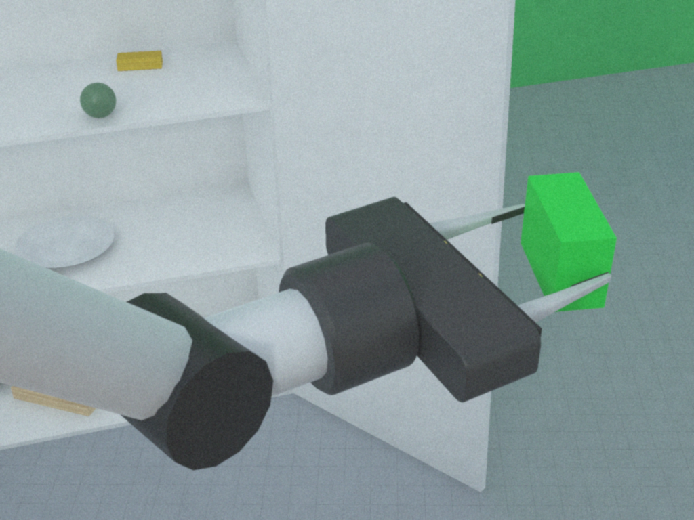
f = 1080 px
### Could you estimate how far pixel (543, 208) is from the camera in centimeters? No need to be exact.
61 centimetres.

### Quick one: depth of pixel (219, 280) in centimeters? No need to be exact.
226 centimetres.

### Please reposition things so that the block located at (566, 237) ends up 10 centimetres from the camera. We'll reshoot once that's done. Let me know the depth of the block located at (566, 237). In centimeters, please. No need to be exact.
59 centimetres.

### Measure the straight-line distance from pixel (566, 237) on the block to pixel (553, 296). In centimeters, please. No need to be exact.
3 centimetres.

